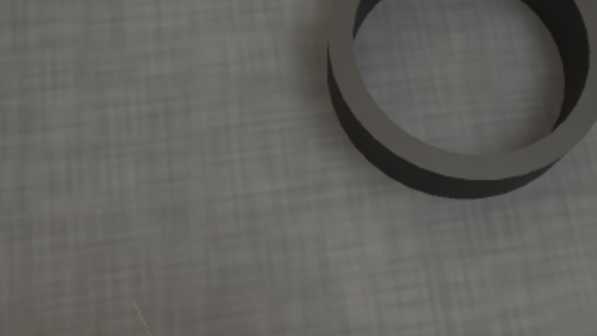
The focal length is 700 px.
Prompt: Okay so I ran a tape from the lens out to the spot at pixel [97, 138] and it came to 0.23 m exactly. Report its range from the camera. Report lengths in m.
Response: 0.23 m

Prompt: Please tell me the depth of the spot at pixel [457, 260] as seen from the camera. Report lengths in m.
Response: about 0.216 m

